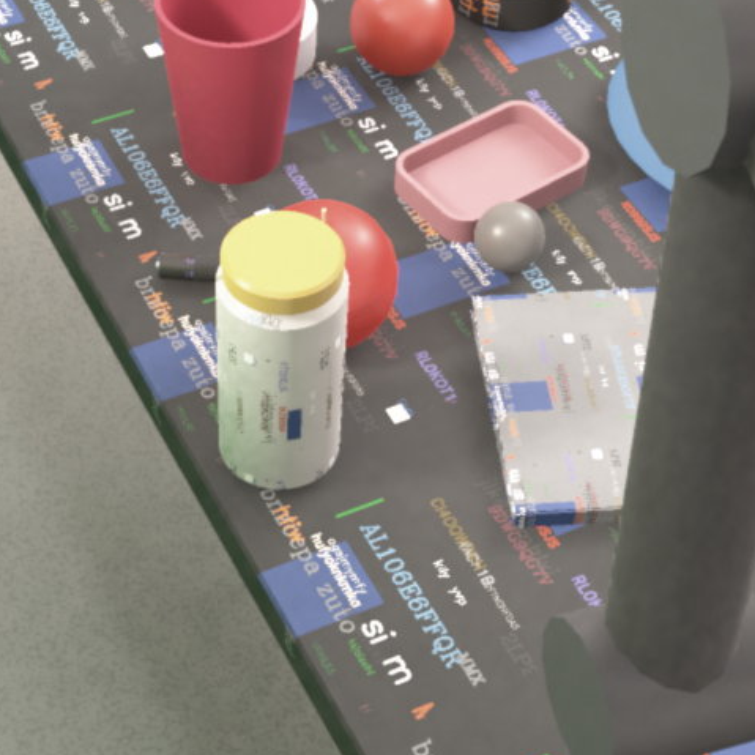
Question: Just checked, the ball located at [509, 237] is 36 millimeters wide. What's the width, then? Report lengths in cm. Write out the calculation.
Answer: Real span = 3.6 cm (your figure)
Answer: 3.6 cm
